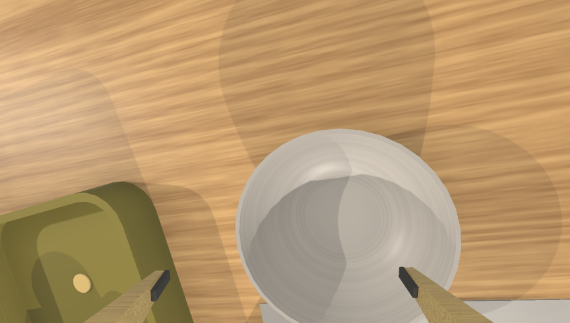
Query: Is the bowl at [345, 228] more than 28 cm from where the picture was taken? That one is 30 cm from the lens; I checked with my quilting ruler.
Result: Yes.
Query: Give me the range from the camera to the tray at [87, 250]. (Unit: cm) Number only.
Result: 38
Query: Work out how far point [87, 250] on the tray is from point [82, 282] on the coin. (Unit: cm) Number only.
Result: 4
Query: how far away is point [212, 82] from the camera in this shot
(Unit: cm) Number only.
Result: 31
